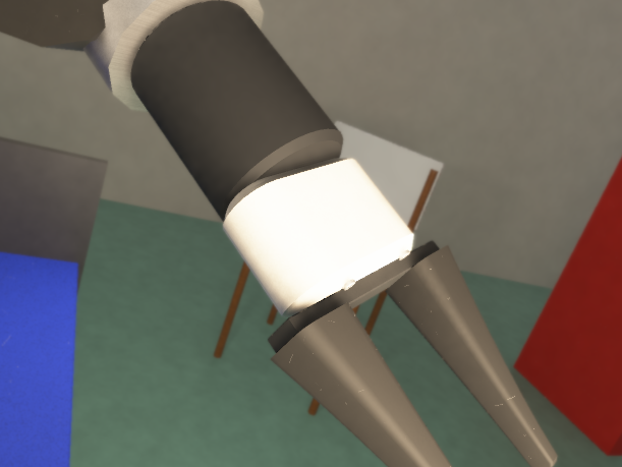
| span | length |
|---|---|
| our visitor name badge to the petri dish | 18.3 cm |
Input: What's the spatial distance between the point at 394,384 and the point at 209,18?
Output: About 14.9 cm.
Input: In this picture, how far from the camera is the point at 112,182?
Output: I'd say 290 cm.
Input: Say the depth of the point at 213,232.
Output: I'd estimate 299.9 cm.
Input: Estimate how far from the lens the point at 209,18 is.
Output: Somewhere near 21.3 cm.
